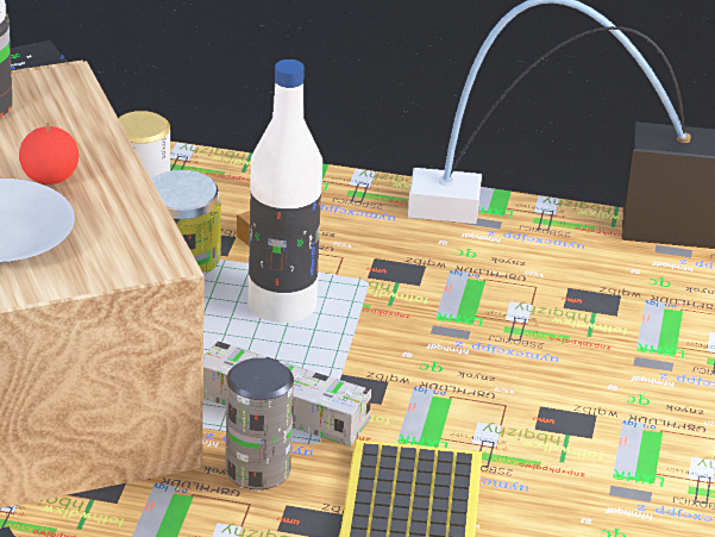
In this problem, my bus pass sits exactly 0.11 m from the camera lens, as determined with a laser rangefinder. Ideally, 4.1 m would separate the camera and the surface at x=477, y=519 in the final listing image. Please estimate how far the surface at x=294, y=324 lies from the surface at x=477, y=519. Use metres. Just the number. 0.37
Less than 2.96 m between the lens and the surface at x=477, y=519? yes
